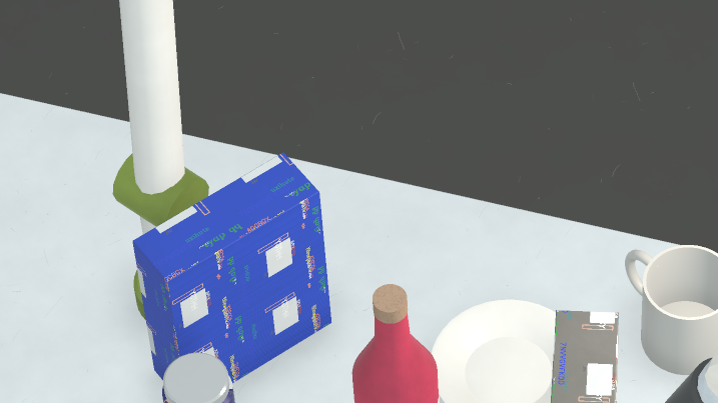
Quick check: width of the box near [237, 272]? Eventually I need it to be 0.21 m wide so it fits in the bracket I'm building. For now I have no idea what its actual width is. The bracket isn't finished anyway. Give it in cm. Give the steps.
Depth ≈ 314.2 cm
Opposite edges: (148, 332), (322, 229)
Span in pixels = √((322 - 148)² + (332 - 229)²) = 202 px
Focal length ≈ 3370 px
True span = depth × span in pixels / focal length = 314.2 × 202 / 3370 = 18.8 cm
